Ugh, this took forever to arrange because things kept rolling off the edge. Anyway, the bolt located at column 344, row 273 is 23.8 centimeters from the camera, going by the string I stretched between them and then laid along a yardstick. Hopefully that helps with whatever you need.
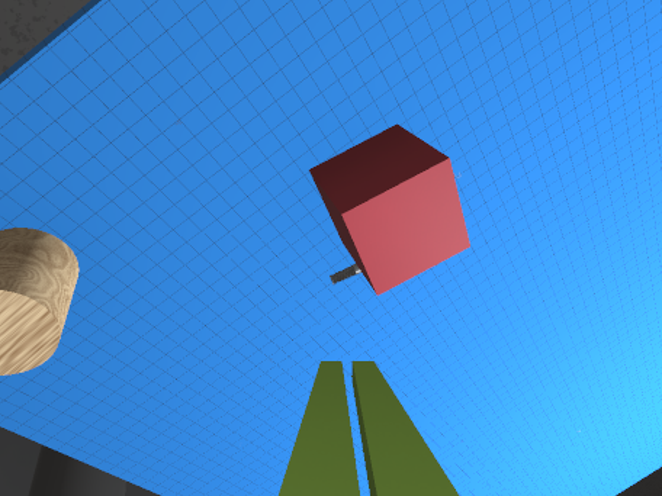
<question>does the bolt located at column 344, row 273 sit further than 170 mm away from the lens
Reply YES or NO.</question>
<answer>YES</answer>
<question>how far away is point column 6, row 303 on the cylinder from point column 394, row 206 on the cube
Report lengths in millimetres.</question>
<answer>144 mm</answer>
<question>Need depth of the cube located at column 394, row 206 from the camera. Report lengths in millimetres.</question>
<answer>175 mm</answer>
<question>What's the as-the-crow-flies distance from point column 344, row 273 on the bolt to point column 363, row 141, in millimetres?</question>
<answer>71 mm</answer>
